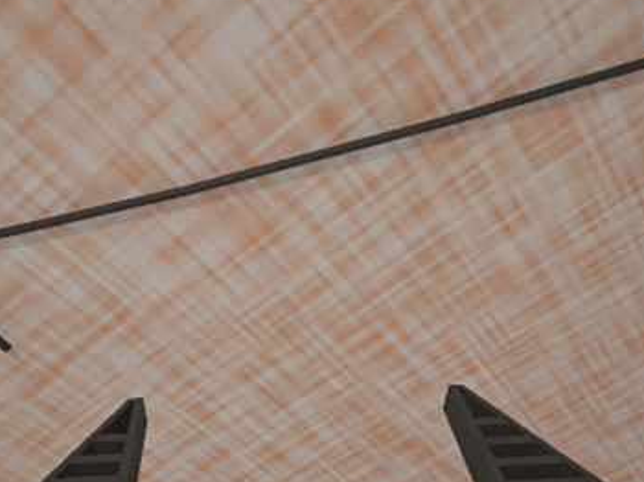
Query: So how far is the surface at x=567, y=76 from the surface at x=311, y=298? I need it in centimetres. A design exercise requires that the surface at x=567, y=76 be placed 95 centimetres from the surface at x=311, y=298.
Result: 9.7
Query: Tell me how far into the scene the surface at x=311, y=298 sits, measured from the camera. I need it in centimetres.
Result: 17.9
